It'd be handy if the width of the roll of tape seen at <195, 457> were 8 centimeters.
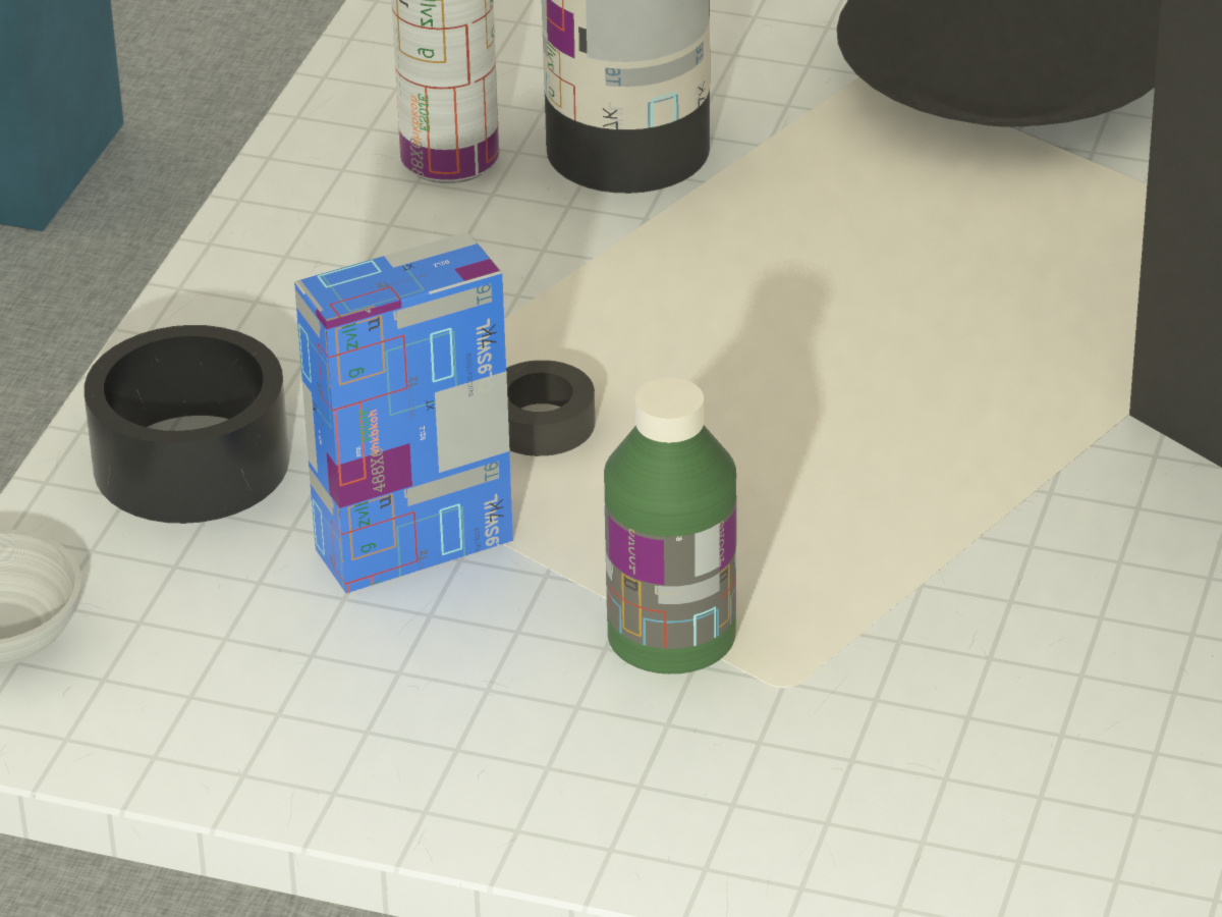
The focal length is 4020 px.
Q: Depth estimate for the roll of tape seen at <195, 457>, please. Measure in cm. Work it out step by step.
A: Actual span ≈ 9.3 cm
Edges: (89, 432), (286, 415)
Span in pixels = √((286 - 89)² + (432 - 415)²) = 198 px
Distance from the camera = focal length × actual span / span in pixels = 4020 × 9.3 / 198 = 188.8 cm
